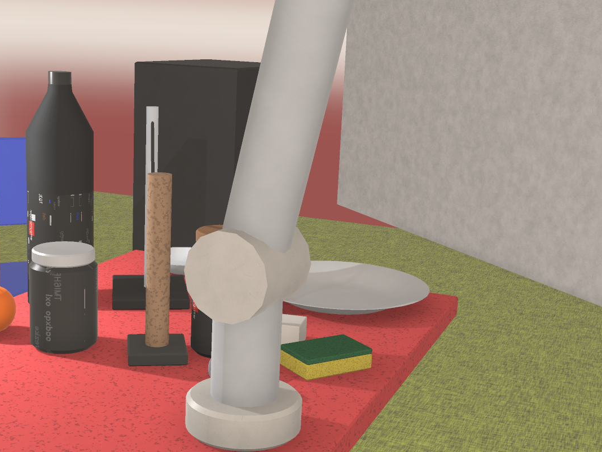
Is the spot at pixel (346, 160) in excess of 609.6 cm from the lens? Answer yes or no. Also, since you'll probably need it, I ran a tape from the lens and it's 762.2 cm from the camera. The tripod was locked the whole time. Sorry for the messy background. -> yes
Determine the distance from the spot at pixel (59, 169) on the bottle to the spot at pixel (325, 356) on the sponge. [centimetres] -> 50.7 cm
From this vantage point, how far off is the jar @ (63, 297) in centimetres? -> 124.7 cm
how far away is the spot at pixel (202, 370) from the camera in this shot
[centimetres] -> 123.5 cm
